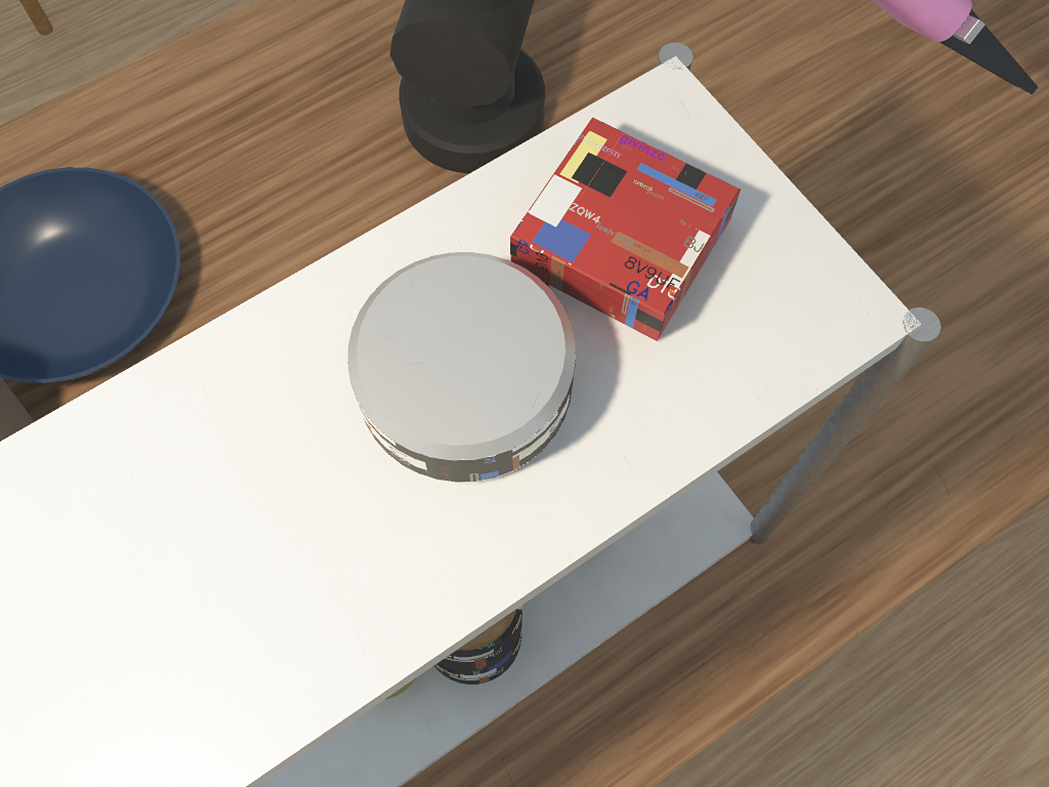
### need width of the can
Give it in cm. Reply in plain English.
The true width of the can is 8 centimeters.

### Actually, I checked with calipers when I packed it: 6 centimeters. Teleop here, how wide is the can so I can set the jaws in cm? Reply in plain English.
Edge to edge, the can spans 6 centimeters.

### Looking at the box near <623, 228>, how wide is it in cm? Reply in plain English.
For the box near <623, 228>, the width is 5 centimeters.

